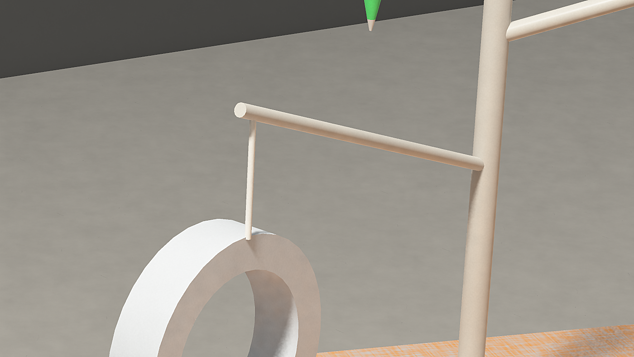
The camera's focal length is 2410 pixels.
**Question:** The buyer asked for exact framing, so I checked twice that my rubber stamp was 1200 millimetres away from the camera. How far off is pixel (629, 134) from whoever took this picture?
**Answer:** It's about 4218 millimetres away.

